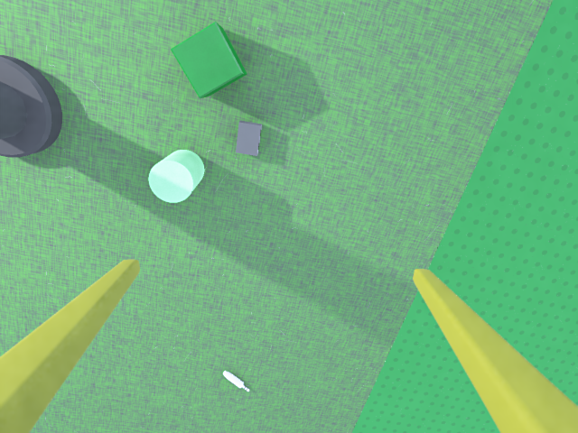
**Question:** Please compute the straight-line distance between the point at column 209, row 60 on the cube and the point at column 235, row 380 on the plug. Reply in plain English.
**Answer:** A straight line from the point at column 209, row 60 on the cube to the point at column 235, row 380 on the plug would be 38.5 cm long.

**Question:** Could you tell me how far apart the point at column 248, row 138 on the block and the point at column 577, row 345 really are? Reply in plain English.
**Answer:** The vector from the point at column 248, row 138 on the block to the point at column 577, row 345 has a length of 168.4 cm.

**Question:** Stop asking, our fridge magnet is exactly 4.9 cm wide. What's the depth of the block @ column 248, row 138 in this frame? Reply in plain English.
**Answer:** The depth of the block @ column 248, row 138 is 32.8 cm.

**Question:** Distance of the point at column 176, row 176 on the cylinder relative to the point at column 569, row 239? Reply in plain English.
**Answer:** The vector from the point at column 176, row 176 on the cylinder to the point at column 569, row 239 has a length of 139.1 cm.

